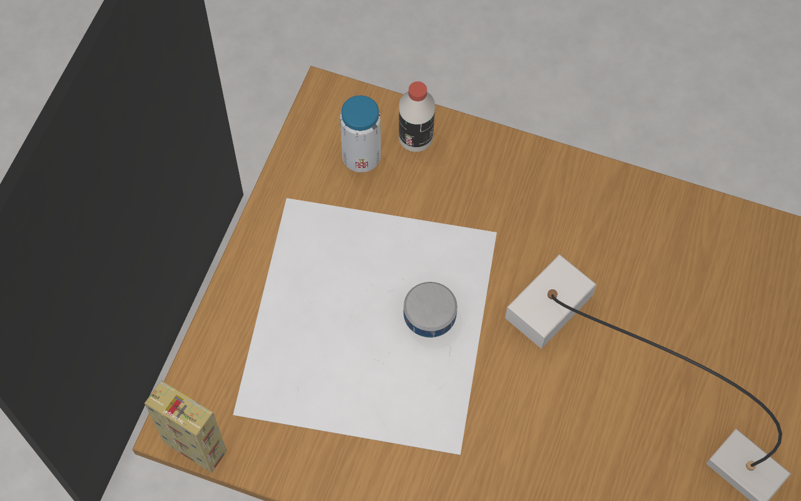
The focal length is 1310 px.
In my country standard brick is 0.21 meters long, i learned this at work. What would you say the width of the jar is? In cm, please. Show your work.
Distance ≈ 210.8 cm
Opposite edges: (341, 133), (380, 133)
Apparent size = 380 − 341 = 39 px
Actual size = distance × apparent size / focal length = 210.8 × 39 / 1310 = 6.3 cm
